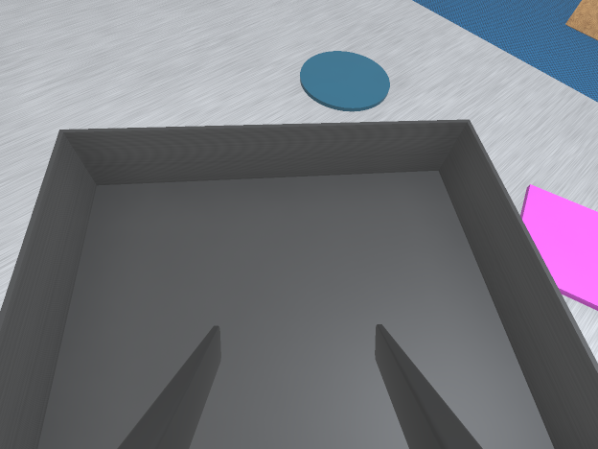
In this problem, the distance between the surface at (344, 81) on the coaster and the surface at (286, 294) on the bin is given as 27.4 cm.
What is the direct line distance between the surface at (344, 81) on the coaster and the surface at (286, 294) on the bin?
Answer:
27.4 cm.
